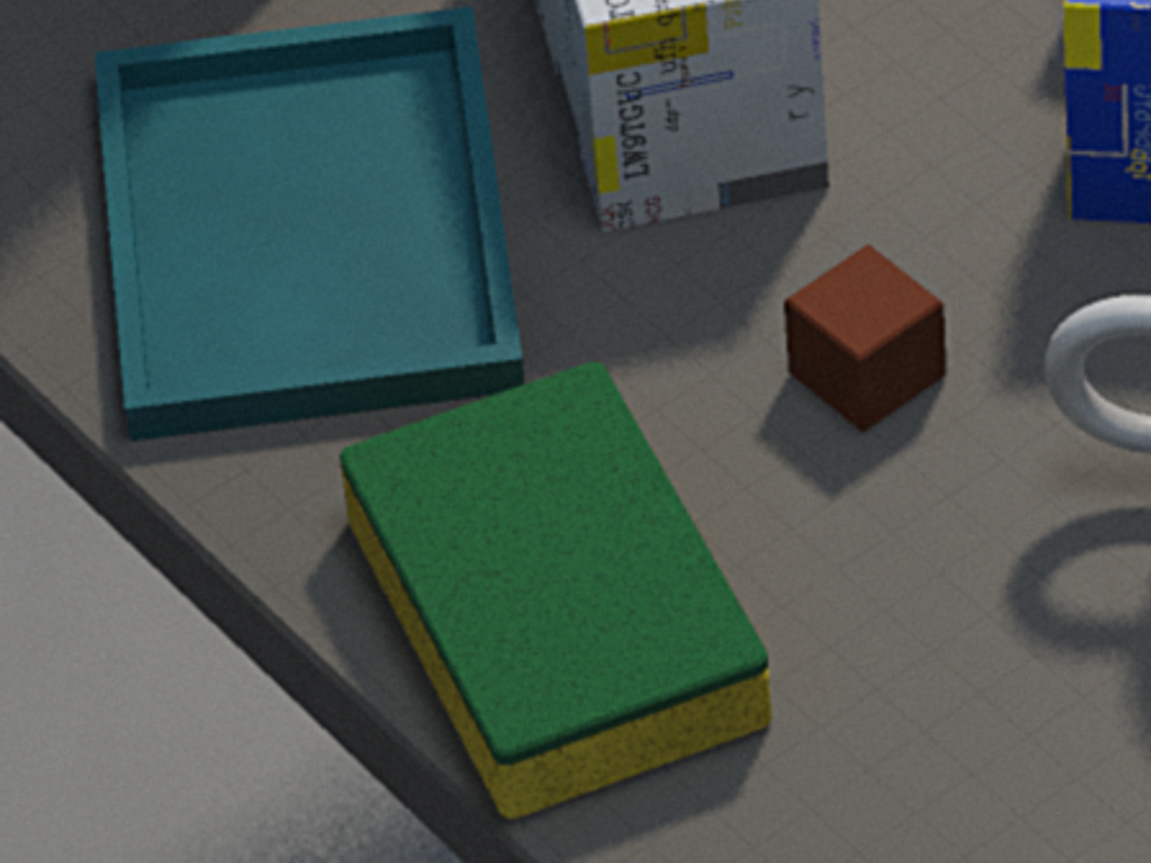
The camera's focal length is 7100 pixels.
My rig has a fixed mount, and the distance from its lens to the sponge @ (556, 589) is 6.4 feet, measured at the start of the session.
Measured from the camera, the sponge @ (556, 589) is 6.4 feet away.
